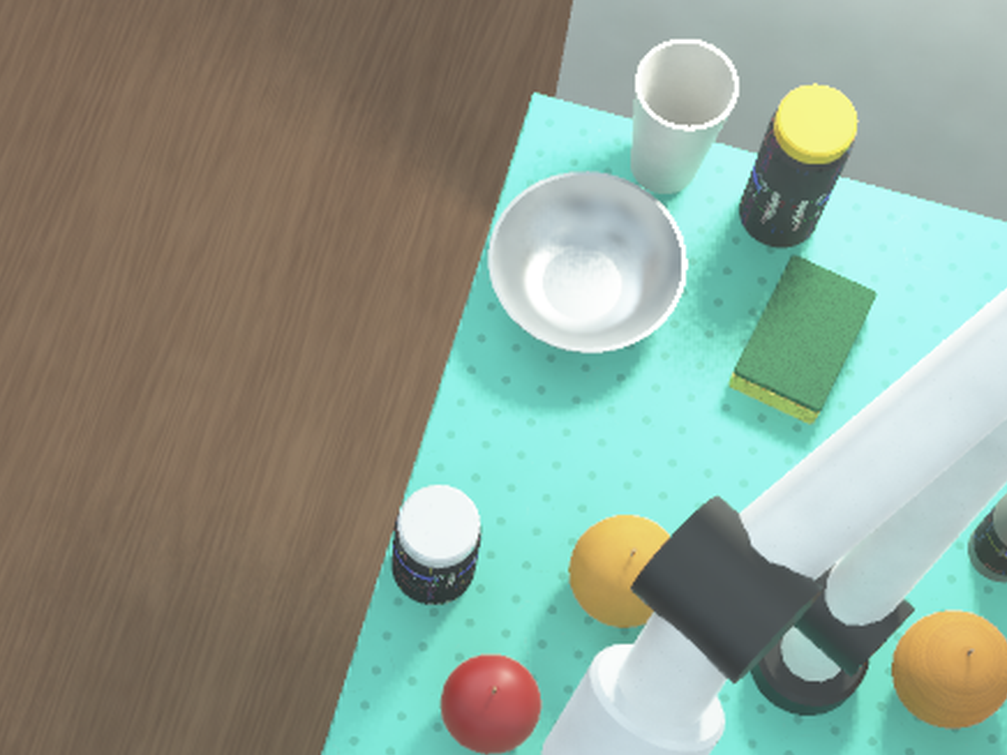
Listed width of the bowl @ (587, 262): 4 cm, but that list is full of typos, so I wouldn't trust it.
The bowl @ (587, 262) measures 14 cm across.
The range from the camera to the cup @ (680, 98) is 157 cm.
